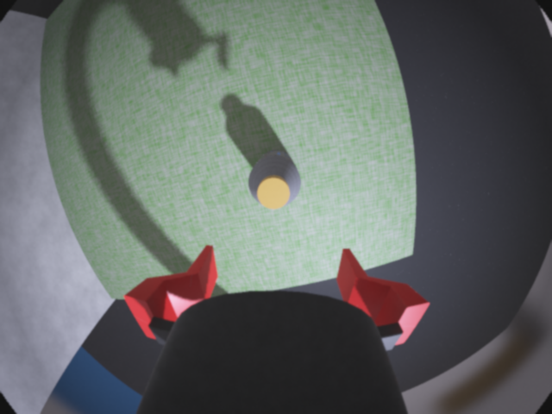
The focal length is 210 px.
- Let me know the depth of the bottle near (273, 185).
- I'd estimate 18.8 cm.
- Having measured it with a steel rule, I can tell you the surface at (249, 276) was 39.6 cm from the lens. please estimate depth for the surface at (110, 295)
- It's 45.3 cm away.
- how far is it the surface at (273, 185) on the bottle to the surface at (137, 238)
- 36.2 cm
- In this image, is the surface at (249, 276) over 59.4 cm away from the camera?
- no
